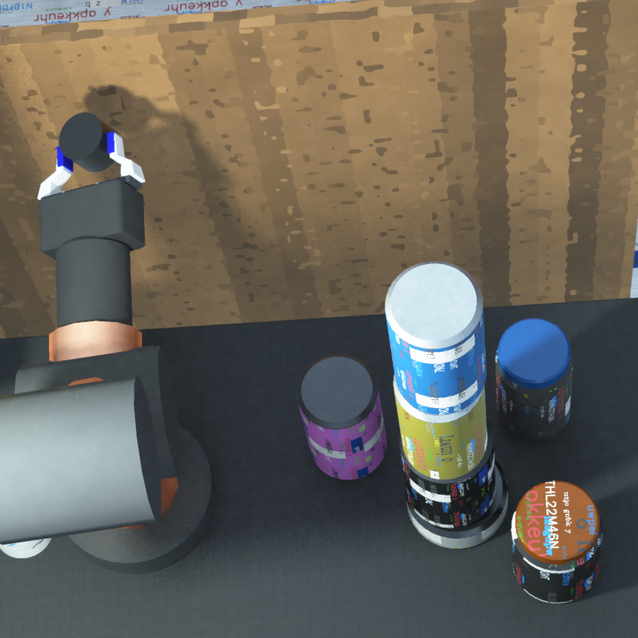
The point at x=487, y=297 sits 2.23 m from the camera.
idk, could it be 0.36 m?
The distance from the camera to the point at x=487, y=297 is 2.23 m.
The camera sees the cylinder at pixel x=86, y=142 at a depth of 1.75 m.
